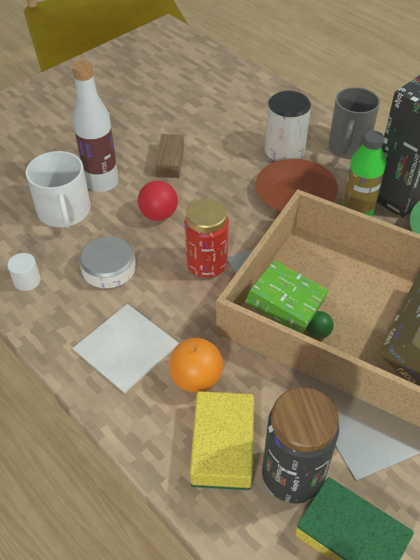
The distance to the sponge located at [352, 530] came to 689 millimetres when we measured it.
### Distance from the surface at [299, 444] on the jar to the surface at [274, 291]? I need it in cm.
about 24.7 cm

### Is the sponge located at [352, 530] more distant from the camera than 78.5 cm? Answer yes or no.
no

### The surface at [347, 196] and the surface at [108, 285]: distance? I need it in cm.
about 37.8 cm

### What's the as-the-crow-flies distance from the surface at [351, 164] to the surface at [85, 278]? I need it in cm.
about 41.2 cm

